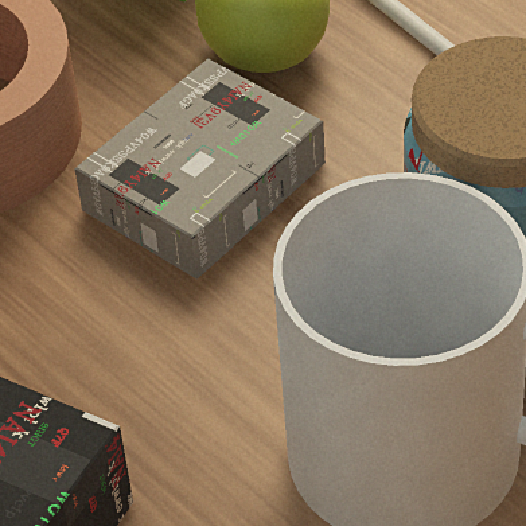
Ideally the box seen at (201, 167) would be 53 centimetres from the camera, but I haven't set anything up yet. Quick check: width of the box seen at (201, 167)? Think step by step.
Depth: about 87.5 cm
Edges: (123, 235), (276, 96)
Span in the image = sqrt((276 - 123)^2 + (235 - 96)^2) = 207 px
Focal length: about 2060 px
True span = depth * span in the image / focal length = 87.5 * 207 / 2060 = 8.8 cm
